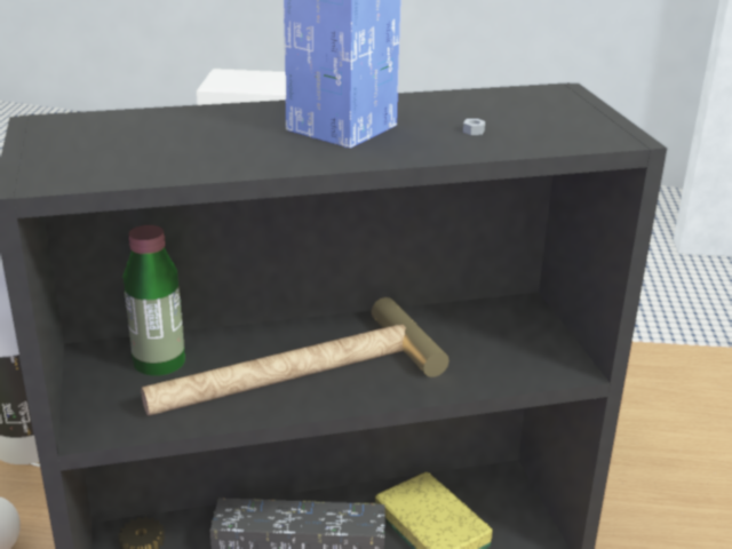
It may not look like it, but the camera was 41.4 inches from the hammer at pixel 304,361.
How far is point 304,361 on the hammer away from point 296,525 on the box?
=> It comes to 9.9 inches.
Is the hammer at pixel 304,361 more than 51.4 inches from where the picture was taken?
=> no
